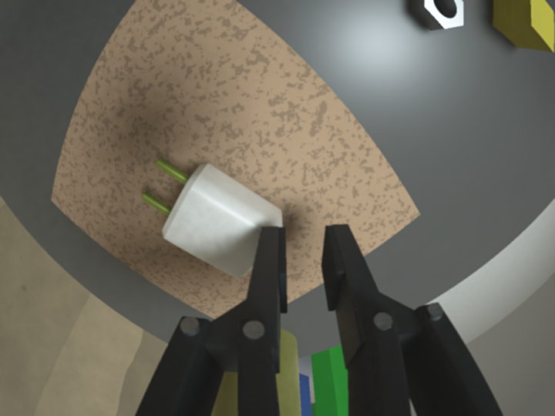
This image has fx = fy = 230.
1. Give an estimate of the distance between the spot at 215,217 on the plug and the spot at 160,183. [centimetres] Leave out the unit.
4.1
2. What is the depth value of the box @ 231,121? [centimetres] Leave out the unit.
8.8
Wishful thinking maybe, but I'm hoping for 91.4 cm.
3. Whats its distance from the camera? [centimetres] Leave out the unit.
8.8
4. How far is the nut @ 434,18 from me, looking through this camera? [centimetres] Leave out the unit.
6.6
